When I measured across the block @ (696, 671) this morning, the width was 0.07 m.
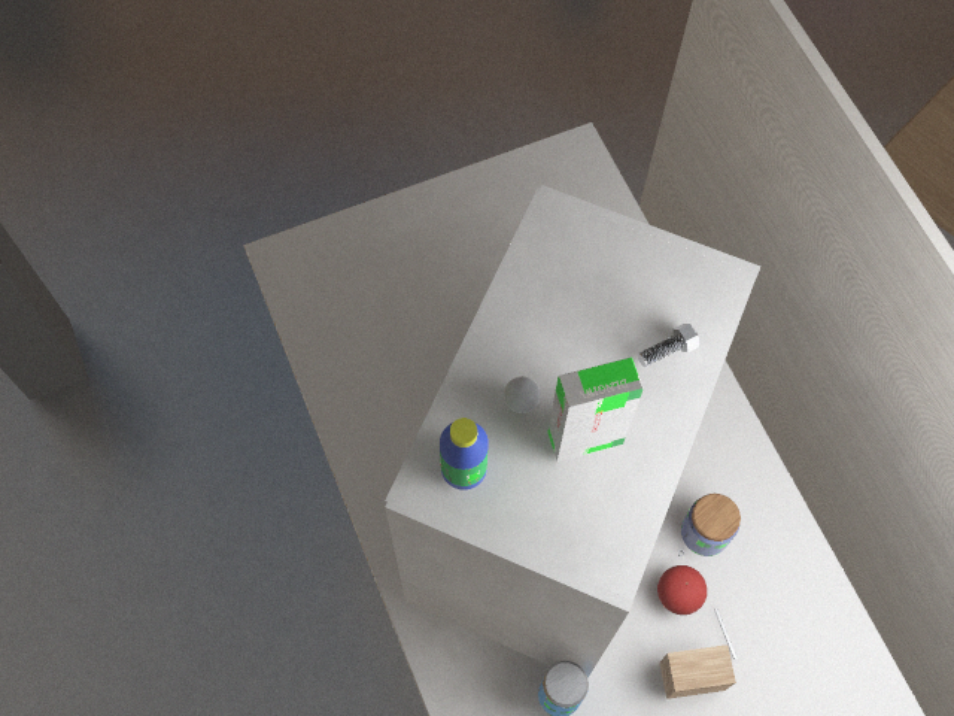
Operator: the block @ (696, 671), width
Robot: 0.07 m.
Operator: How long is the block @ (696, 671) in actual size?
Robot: 0.12 m.
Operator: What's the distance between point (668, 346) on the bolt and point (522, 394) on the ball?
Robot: 0.22 m.
